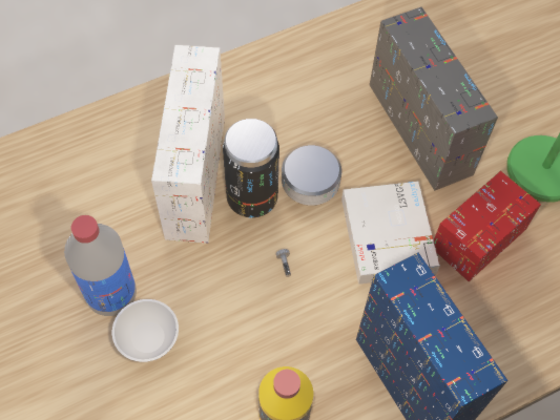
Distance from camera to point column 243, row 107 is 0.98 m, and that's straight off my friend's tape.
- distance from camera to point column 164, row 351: 0.823 m
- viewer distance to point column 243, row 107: 0.98 m
